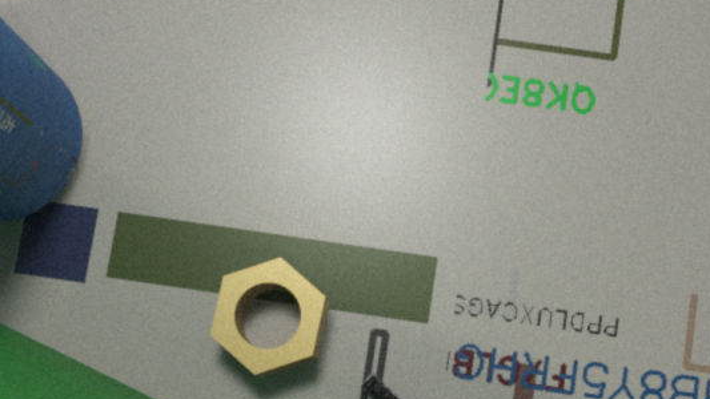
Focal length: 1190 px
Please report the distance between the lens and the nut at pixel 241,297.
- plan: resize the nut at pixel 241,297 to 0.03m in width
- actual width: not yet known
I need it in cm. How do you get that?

Physical span ≈ 4.5 cm
Edge pixels: (224, 277), (316, 358)
Span in pixels = √((316 - 224)² + (358 - 277)²) = 123 px
Distance = focal length × physical span / span in pixels = 1190 × 4.5 / 123 = 43.5 cm
